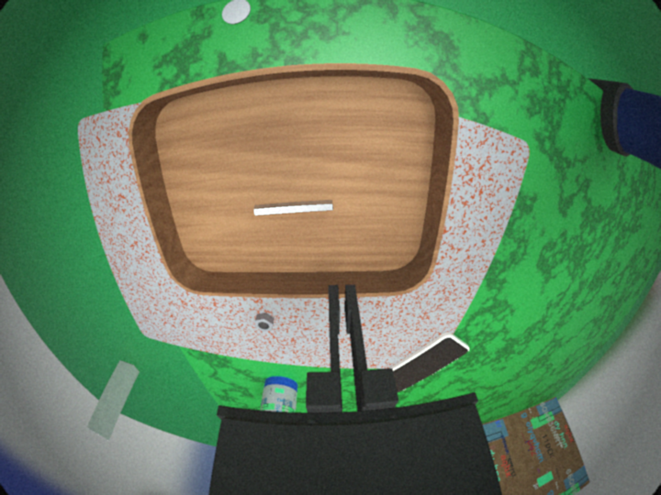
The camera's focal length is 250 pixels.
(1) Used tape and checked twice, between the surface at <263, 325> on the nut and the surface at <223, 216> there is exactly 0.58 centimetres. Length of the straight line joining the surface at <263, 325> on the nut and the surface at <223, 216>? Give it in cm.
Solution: Roughly 13.1 centimetres. The 0.58 centimetres figure must have the wrong number or unit.
